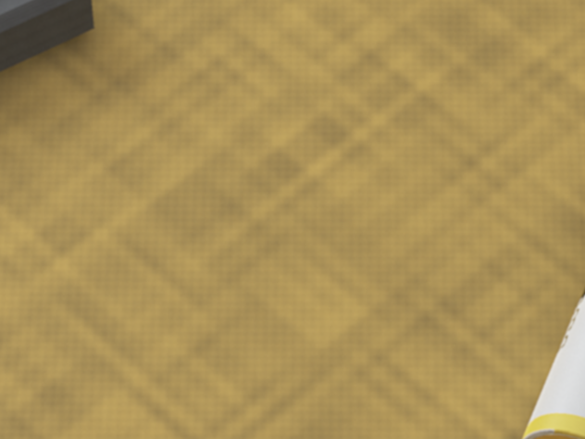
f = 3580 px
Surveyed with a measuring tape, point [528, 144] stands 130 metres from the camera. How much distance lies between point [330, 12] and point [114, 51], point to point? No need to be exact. 0.04 metres.
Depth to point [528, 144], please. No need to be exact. That 130 metres doesn't fit this picture. I'd estimate 0.62 metres.
